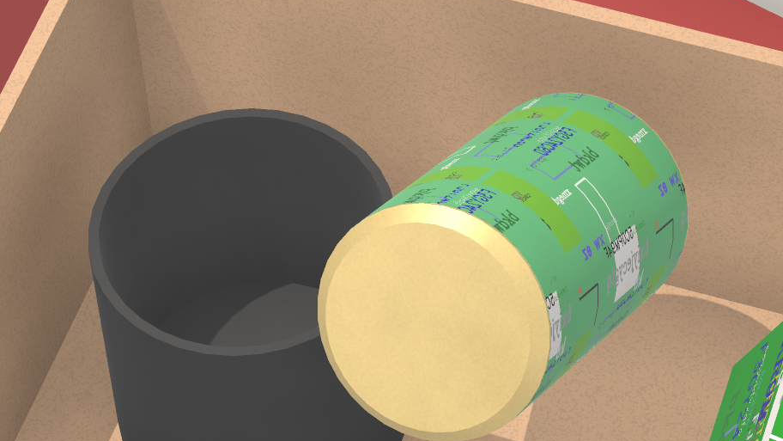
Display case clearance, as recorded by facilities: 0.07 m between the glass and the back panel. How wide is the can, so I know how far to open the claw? approx. 0.06 m
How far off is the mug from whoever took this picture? approx. 1.47 m
